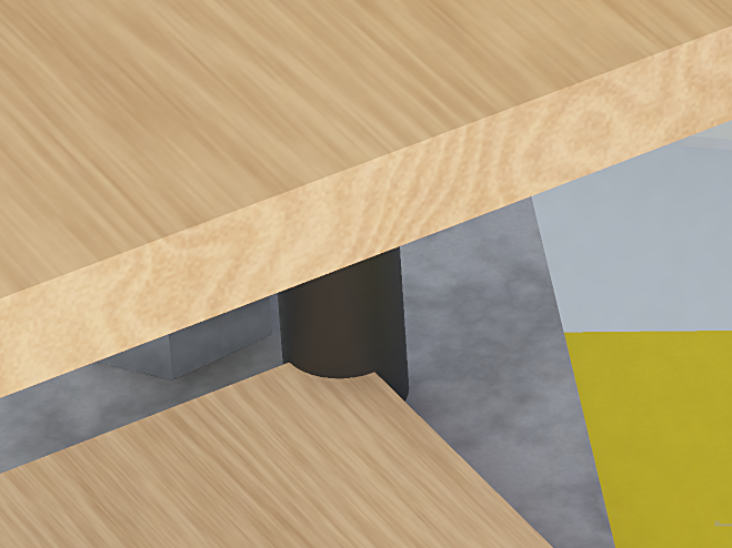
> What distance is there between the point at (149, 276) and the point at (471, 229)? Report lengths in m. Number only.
0.485
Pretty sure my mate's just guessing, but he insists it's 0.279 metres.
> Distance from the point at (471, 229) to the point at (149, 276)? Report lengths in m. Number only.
0.485
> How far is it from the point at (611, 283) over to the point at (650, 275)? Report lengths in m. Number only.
0.017
